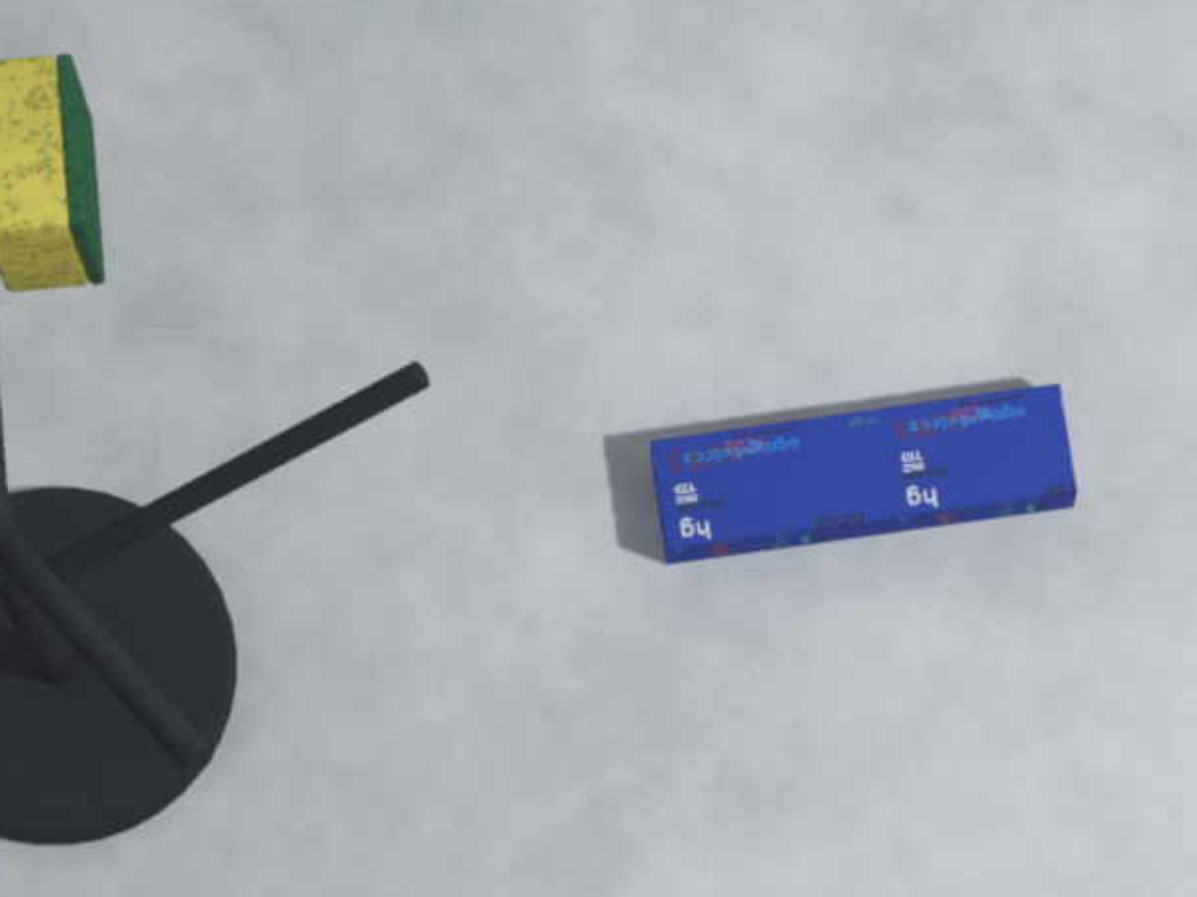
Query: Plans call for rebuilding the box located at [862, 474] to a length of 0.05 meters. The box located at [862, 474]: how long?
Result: 0.17 meters.
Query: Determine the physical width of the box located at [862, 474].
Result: 0.05 meters.
